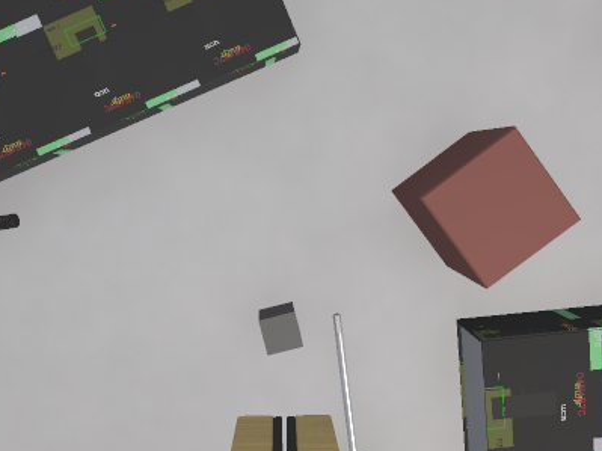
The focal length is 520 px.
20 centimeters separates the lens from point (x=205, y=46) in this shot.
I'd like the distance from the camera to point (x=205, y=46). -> 20 centimeters
